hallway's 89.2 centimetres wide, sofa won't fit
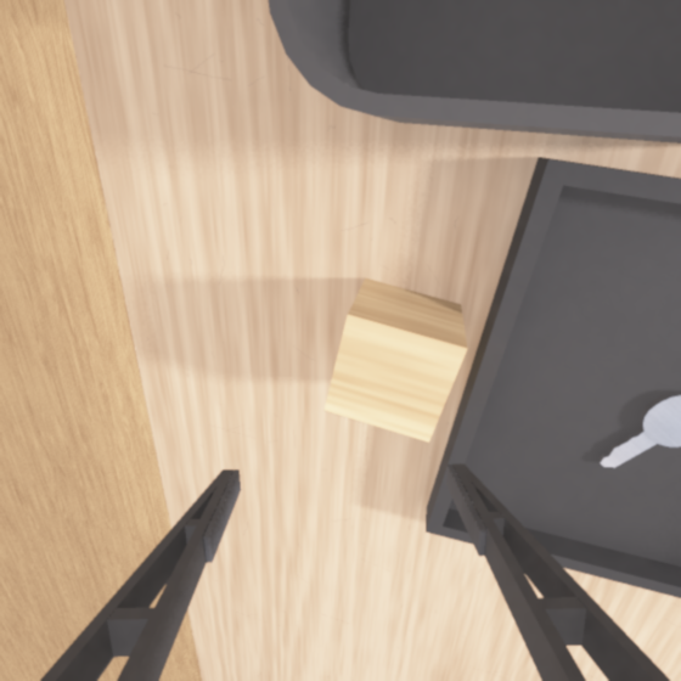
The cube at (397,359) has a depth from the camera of 14.6 centimetres.
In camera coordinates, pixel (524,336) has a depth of 17.3 centimetres.
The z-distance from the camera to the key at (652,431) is 17.6 centimetres.
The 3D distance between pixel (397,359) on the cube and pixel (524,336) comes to 6.2 centimetres.
